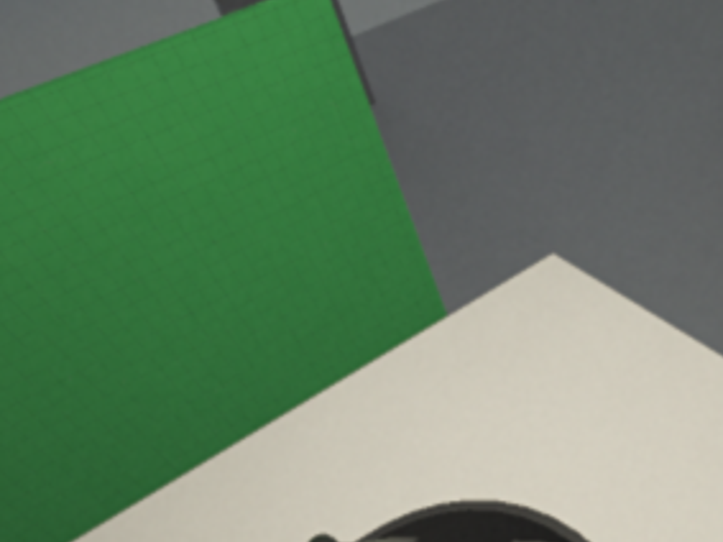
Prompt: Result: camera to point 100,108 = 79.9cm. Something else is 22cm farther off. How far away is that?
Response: 101.9cm

